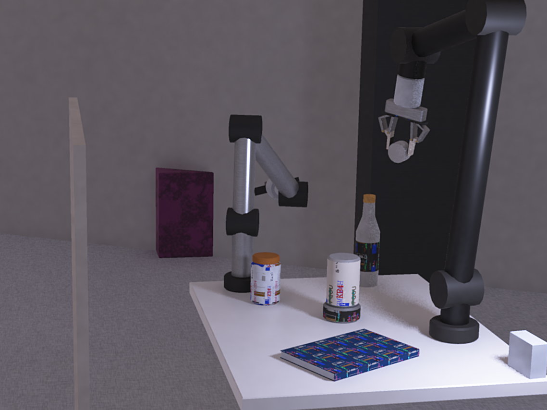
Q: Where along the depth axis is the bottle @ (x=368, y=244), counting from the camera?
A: about 2.55 m
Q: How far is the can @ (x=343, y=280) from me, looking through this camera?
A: about 2.27 m
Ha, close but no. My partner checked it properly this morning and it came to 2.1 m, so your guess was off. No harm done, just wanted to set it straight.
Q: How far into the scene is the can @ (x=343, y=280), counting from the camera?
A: 2.1 m
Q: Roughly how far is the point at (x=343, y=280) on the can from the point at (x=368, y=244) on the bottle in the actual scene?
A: about 0.28 m
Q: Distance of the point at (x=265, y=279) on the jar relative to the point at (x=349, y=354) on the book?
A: about 0.37 m
